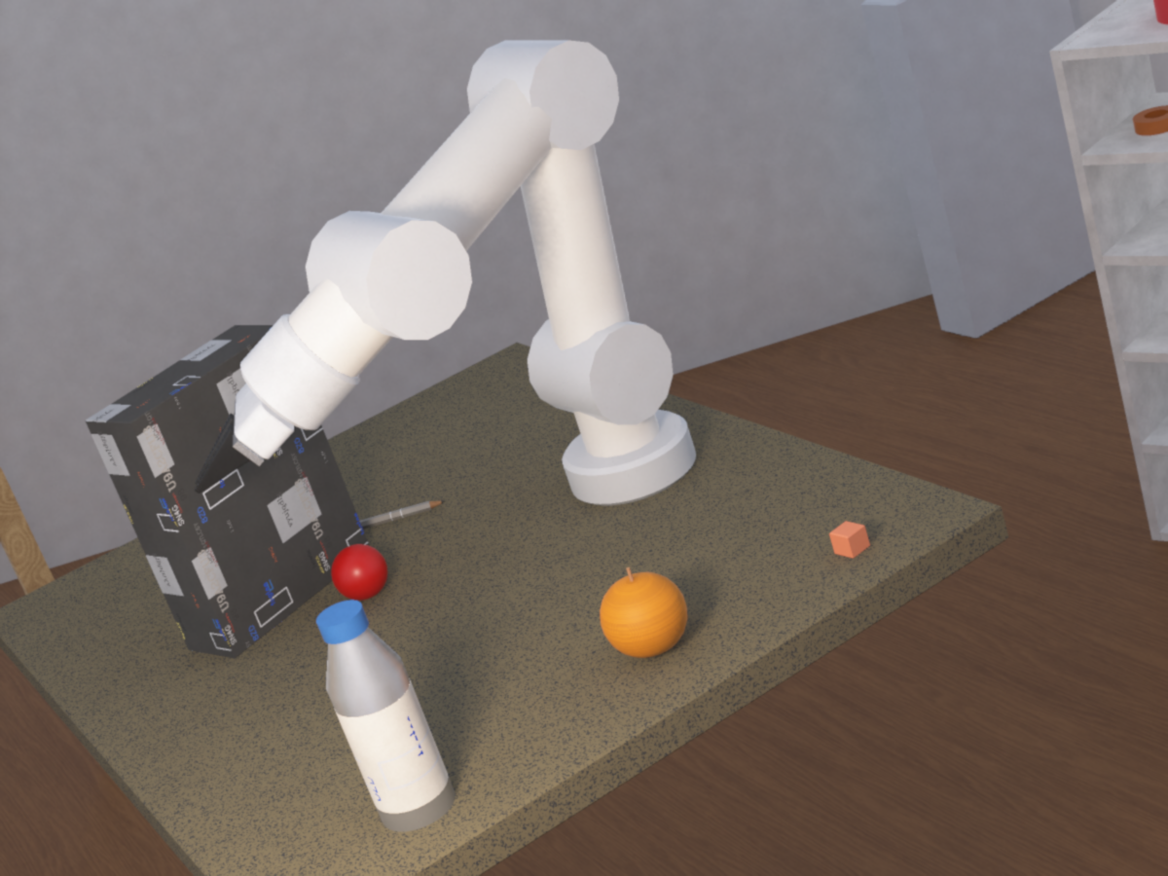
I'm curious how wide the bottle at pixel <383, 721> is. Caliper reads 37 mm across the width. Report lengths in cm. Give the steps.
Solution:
Real span = 3.7 cm (as stated)
So the width is 3.7 cm.
